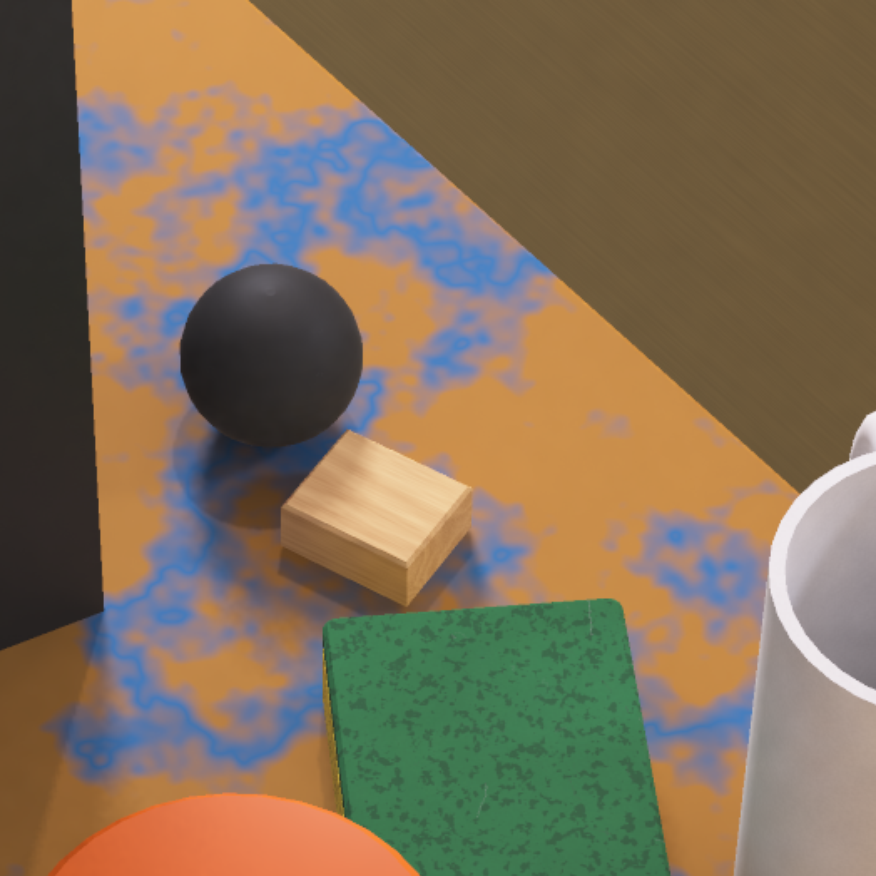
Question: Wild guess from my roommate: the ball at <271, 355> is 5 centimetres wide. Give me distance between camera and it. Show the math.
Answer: Real size ≈ 3.9 cm
Edge pixels: (181, 356), (361, 356)
Apparent size = 361 - 181 = 180 px
Focal length ≈ 4730 px
Distance from the camera = focal length * real size / apparent size = 4730 * 3.9 / 180 = 102.5 cm
